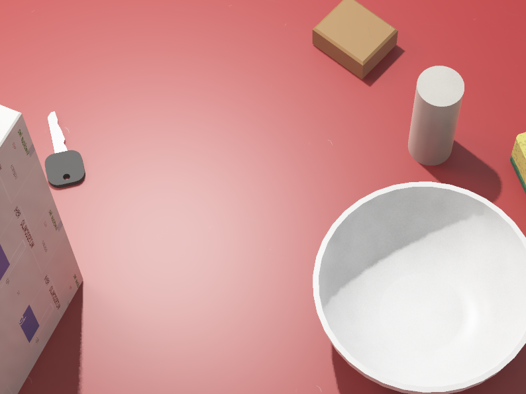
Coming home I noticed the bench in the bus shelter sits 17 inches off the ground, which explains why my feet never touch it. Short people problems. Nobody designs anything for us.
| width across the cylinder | 1 inch. |
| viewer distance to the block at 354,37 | 31.5 inches. |
